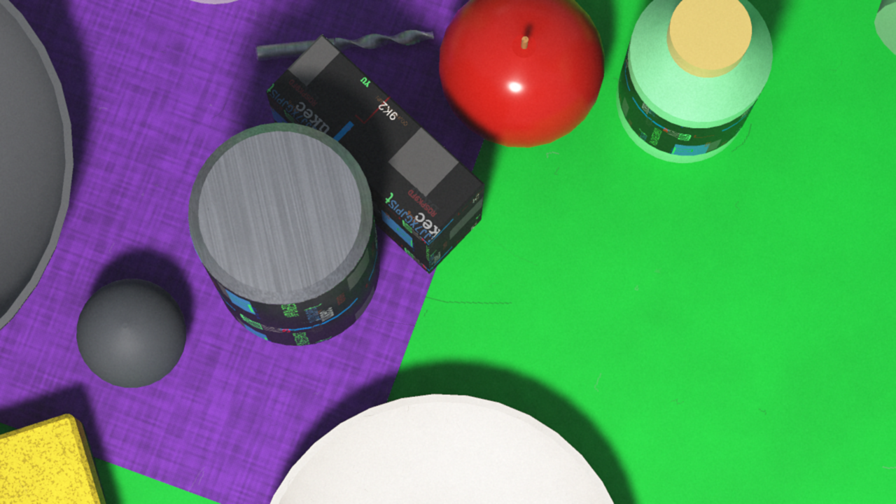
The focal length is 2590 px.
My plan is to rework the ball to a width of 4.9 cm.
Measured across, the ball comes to 4.2 cm.
